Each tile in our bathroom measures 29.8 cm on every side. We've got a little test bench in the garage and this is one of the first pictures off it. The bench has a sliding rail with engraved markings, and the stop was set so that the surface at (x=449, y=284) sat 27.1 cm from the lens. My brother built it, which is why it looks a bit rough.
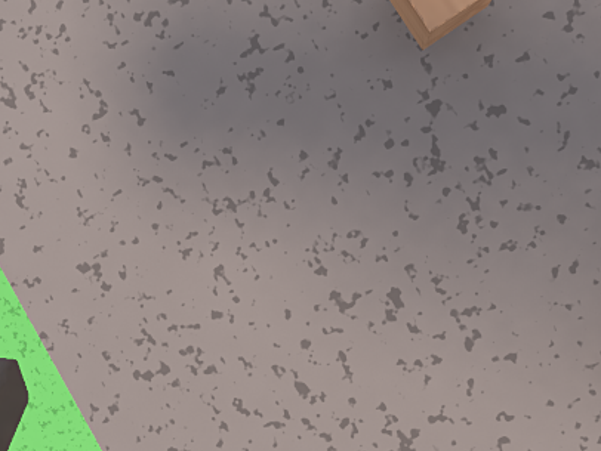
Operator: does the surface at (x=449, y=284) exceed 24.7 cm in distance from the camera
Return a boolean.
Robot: True
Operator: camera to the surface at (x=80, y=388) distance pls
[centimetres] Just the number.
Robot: 29.1
